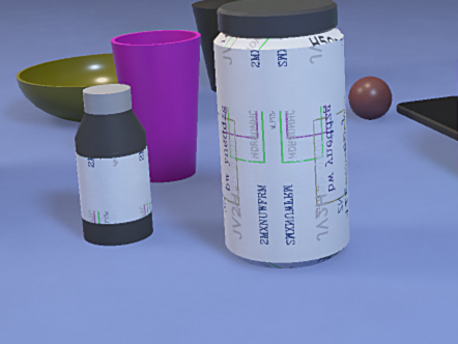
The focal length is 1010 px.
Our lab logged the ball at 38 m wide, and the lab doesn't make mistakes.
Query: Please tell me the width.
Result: 38 m can't be right. It looks like about 38 millimeters.
